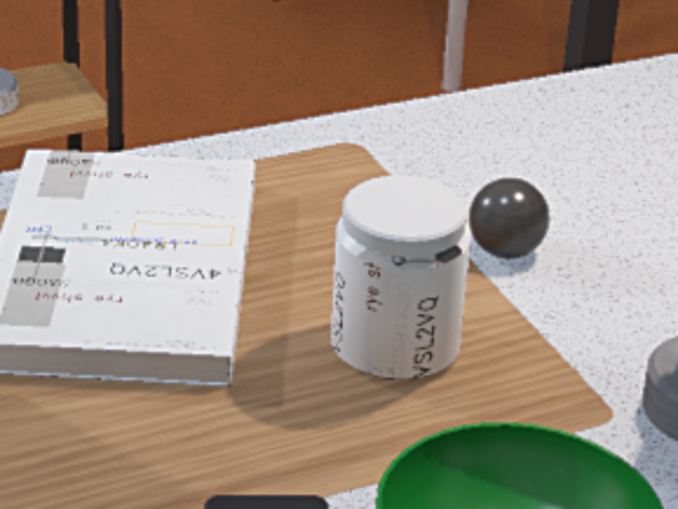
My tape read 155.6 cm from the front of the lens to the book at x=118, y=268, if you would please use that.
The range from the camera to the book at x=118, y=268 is 155.6 cm.
